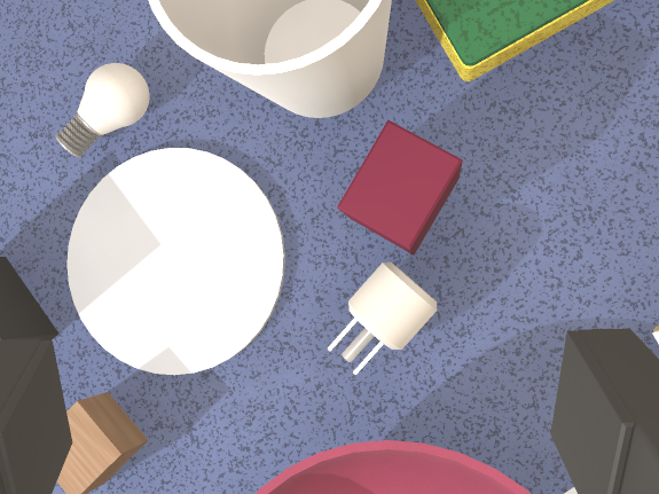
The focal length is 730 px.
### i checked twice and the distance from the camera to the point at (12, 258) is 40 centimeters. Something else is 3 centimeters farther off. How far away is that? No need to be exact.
43 centimeters

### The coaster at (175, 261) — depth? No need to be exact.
38 centimeters

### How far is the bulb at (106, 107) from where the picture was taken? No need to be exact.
36 centimeters

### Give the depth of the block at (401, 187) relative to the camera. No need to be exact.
32 centimeters

